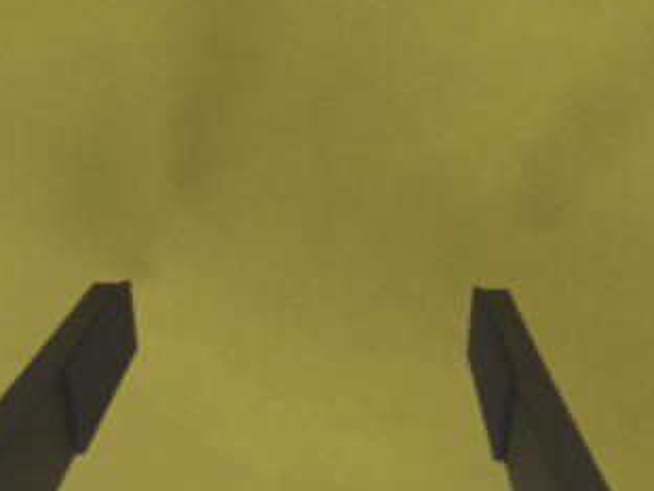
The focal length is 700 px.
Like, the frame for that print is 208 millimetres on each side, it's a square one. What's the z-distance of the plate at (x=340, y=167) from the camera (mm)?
165 millimetres.
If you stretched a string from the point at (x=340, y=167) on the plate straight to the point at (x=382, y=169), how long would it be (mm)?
10 millimetres.
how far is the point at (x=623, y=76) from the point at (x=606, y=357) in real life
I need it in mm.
74 millimetres.
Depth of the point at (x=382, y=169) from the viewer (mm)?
164 millimetres.
